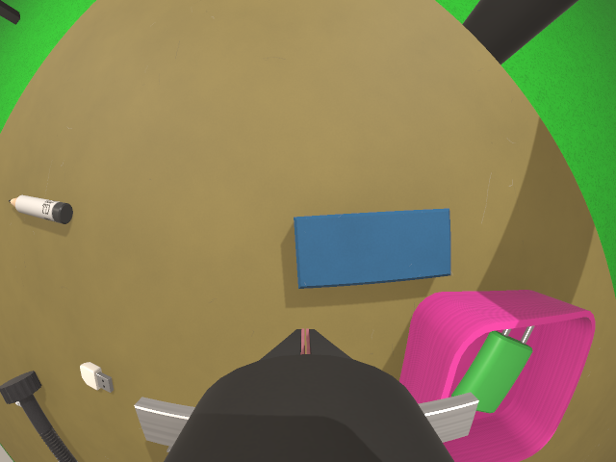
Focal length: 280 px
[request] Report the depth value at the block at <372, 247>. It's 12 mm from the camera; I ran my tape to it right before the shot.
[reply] 12 mm can't be right. It looks like about 11.7 centimetres.
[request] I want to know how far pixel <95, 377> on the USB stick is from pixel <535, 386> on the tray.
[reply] 29.5 centimetres
